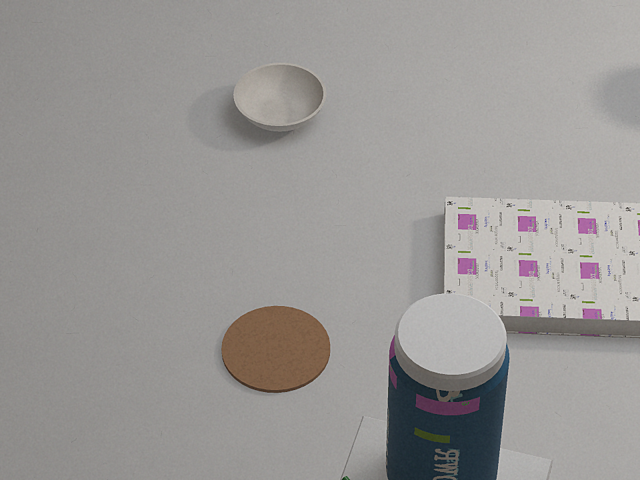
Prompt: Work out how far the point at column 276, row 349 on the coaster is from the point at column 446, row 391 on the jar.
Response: Looks like 527 millimetres.

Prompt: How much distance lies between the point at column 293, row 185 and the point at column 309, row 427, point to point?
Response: Around 286 millimetres, point to point.

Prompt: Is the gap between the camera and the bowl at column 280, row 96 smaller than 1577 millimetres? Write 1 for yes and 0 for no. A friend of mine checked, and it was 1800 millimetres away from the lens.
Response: 0

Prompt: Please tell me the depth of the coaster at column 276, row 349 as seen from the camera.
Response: That's 1586 millimetres.

